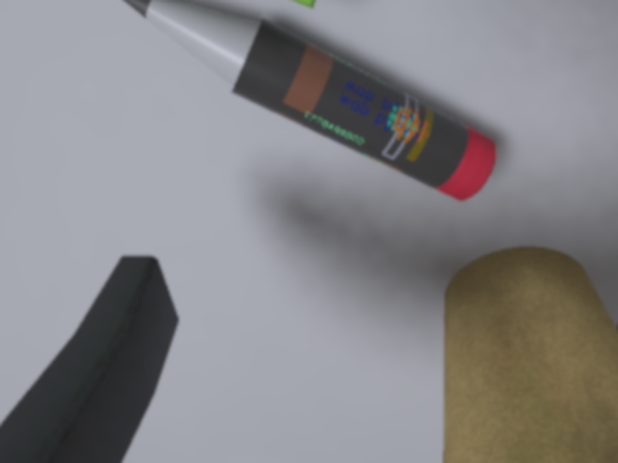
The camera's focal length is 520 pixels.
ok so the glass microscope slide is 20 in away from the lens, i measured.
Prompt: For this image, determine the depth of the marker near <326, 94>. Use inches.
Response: 4.6 in

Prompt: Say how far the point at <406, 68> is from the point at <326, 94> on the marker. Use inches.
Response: 1 in

